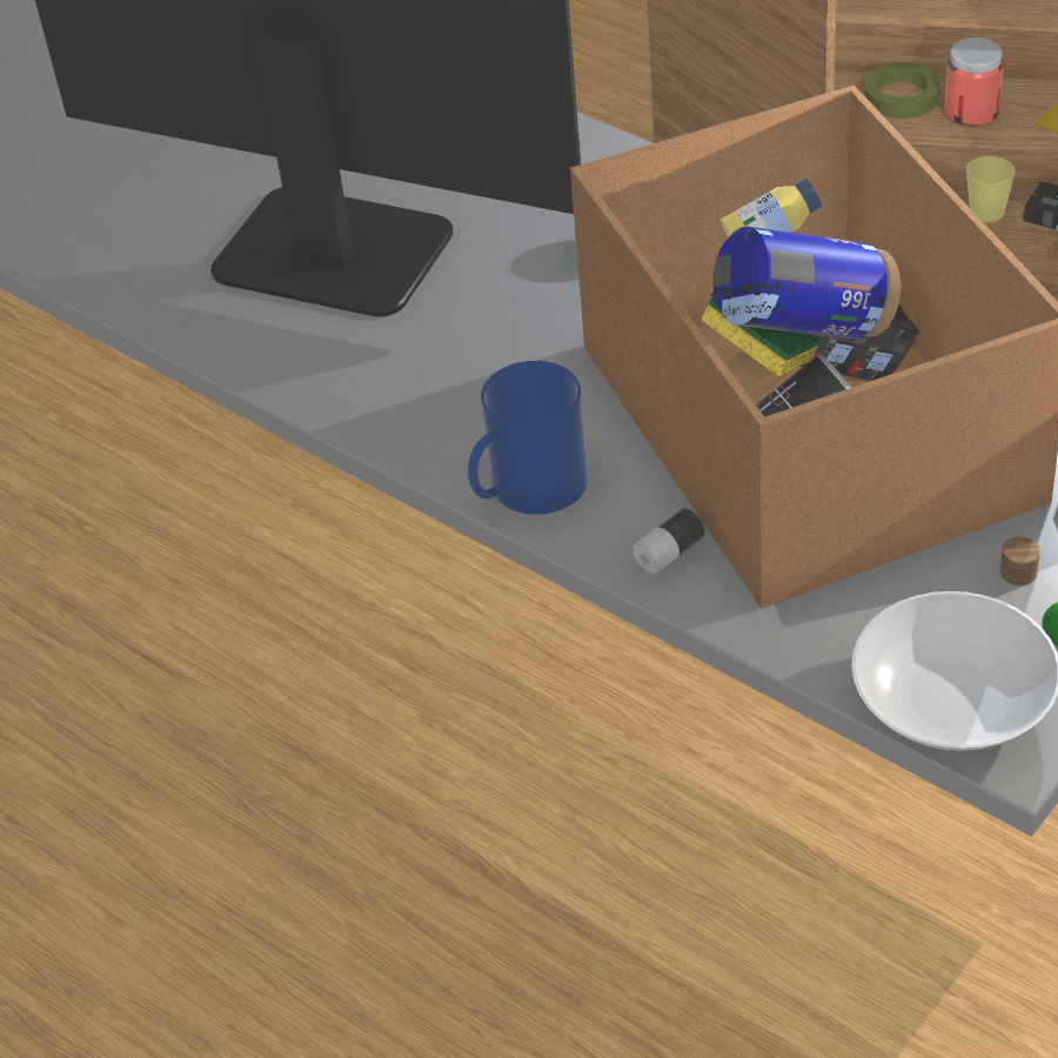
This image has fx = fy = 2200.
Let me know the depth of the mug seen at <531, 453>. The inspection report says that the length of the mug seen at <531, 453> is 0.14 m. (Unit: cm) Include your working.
Real size = 14.0 cm (from the question)
Endpoints: (527, 361), (527, 513)
Size in the image = 513 - 361 = 152 px
Distance = focal length · real size / size in the image = 2200 · 14.0 / 152 = 202.6 cm
